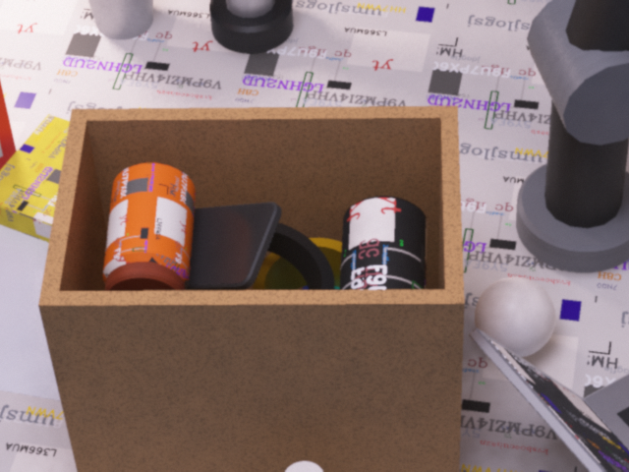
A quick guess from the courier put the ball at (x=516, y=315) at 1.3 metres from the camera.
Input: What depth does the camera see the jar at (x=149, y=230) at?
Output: Approx. 1.36 metres
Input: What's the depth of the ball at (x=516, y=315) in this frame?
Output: Approx. 1.49 metres
